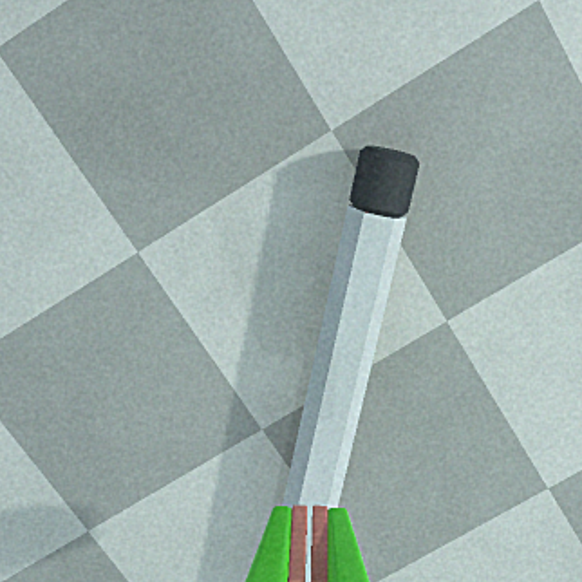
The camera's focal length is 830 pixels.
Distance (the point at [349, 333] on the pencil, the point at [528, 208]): 3.8 cm
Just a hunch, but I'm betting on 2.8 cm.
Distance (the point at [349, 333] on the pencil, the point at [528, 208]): 3.8 cm
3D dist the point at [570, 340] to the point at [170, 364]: 7.3 cm
